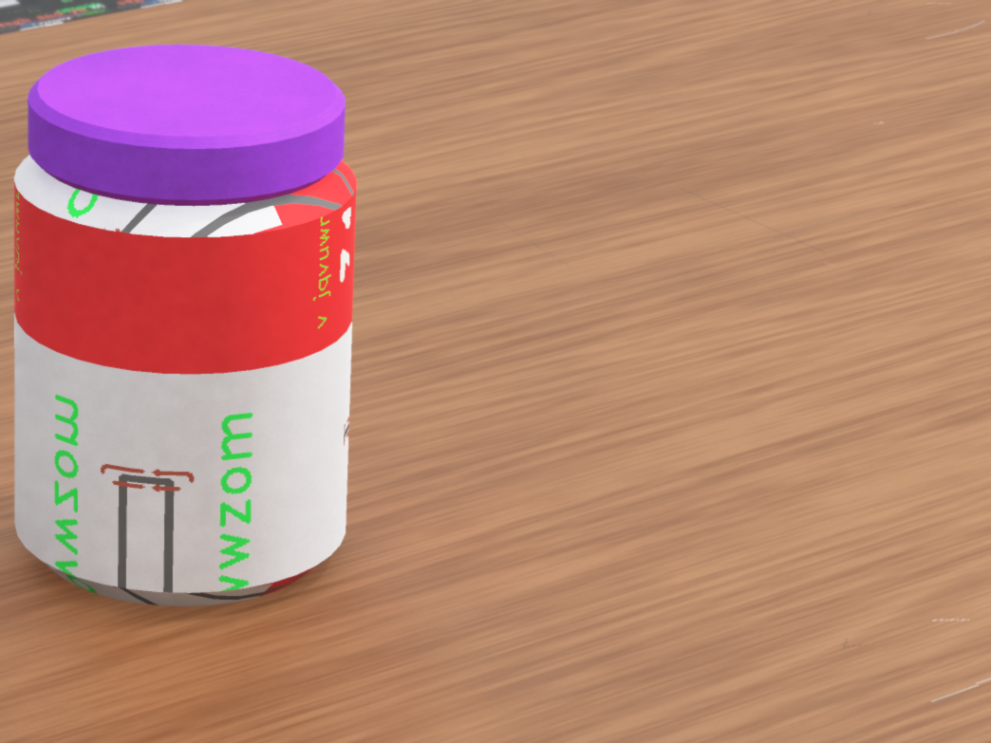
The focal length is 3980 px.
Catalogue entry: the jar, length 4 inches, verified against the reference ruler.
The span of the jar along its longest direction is 4 inches.
